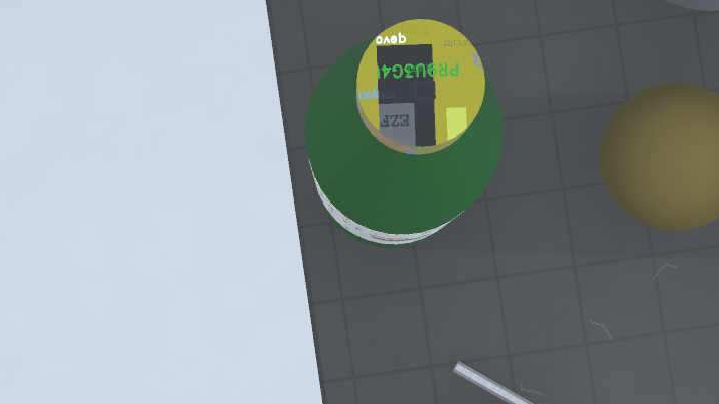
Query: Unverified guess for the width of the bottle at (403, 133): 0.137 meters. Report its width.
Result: 0.059 meters.
